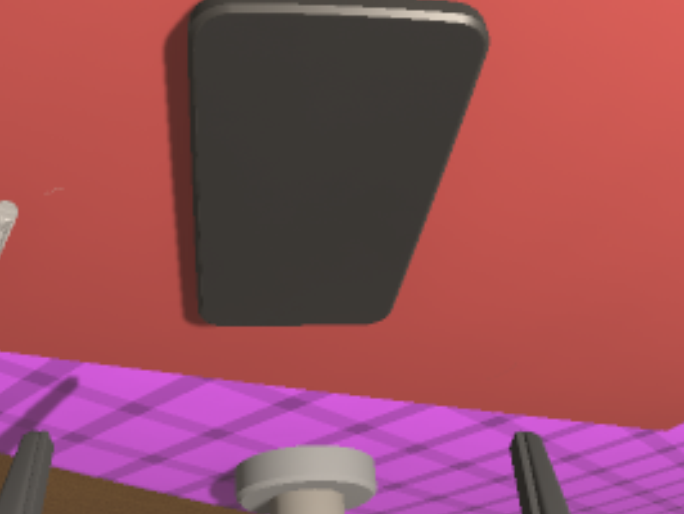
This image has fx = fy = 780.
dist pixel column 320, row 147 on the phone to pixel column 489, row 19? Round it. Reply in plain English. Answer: That's roughly 6cm.
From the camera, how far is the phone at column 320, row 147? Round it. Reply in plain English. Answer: Roughly 22cm.
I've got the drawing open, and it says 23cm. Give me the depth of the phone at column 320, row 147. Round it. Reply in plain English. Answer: 23cm from the camera.
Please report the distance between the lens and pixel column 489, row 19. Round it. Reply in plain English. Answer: Depth: 20cm.
